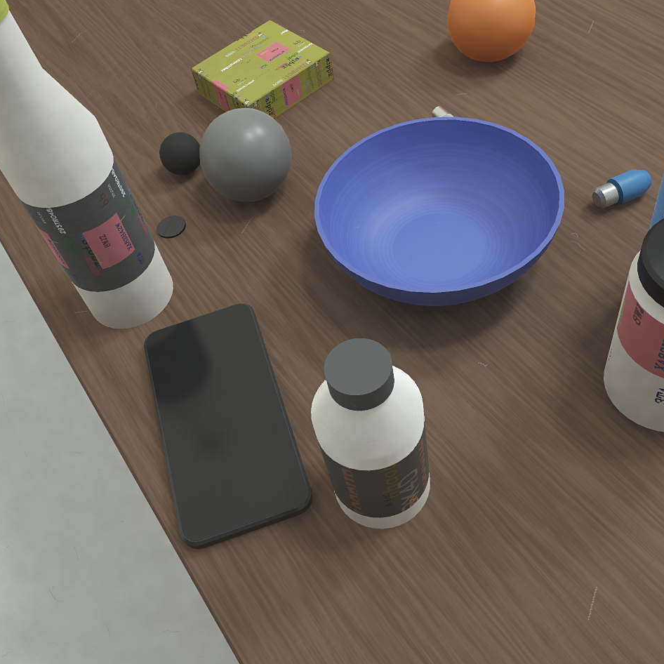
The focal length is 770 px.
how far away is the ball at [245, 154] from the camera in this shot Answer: 53 centimeters
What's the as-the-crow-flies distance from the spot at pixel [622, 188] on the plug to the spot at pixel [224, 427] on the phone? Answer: 30.3 centimeters
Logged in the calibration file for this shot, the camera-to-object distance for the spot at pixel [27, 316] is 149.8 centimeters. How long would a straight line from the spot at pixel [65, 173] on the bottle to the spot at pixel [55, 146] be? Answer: 1.7 centimeters
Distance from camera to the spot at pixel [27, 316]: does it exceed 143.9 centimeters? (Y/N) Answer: Y
